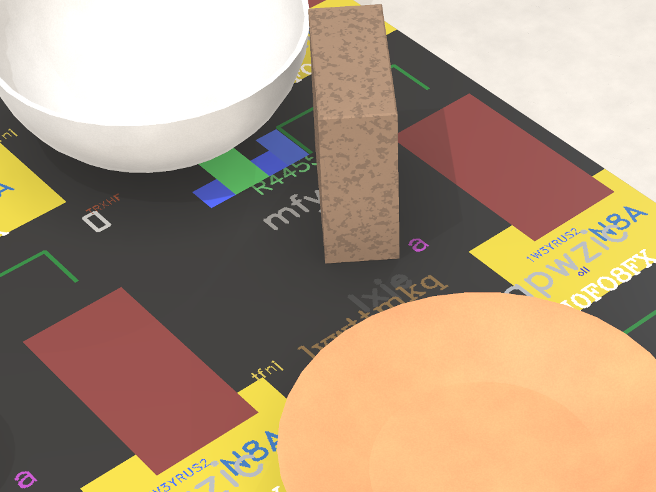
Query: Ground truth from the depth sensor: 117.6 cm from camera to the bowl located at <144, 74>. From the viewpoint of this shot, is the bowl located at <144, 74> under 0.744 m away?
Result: no
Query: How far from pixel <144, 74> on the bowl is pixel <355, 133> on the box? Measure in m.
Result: about 0.237 m
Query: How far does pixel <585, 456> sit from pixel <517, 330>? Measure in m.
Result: about 0.084 m
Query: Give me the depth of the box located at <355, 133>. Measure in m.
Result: about 0.985 m
